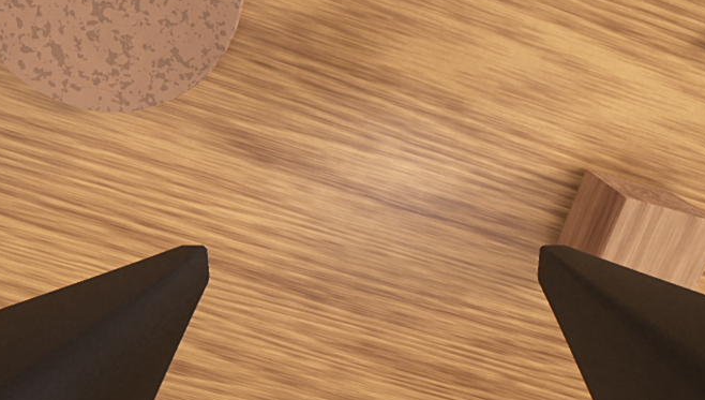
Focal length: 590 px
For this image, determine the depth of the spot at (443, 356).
Approx. 22.1 cm.

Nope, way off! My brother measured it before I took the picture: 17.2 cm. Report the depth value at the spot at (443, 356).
17.2 cm.

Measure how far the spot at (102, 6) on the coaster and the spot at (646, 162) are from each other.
Approx. 14.3 cm.

